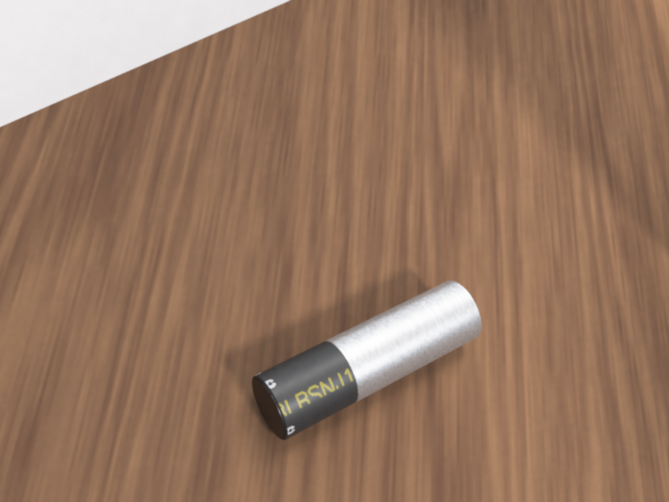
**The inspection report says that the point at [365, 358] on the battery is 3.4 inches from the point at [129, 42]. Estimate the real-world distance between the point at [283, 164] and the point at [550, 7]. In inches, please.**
3.6 inches

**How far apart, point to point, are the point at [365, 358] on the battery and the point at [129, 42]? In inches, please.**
3.4 inches

